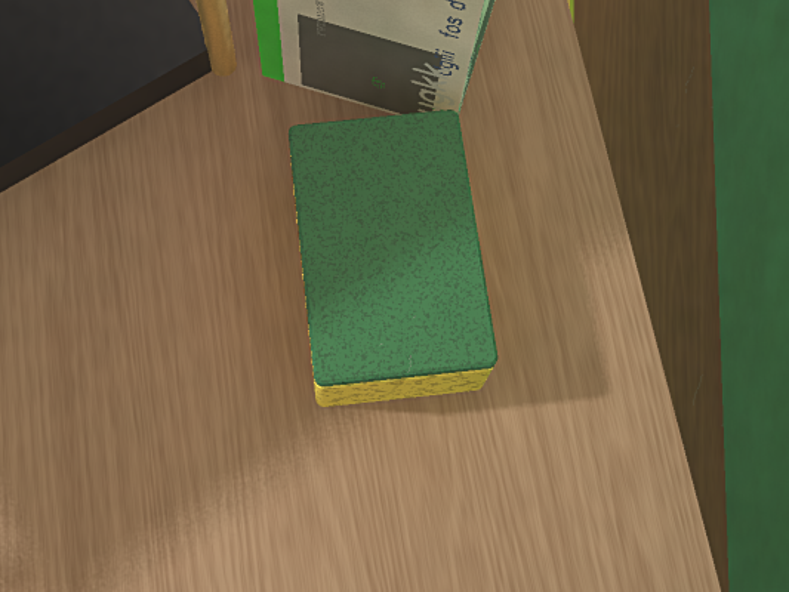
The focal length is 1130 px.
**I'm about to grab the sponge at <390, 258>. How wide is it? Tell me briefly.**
About 0.056 m.

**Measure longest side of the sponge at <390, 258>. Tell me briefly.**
Looks like 0.092 m.

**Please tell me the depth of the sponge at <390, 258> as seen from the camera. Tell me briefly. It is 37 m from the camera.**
37 m can't be right. It looks like about 0.357 m.

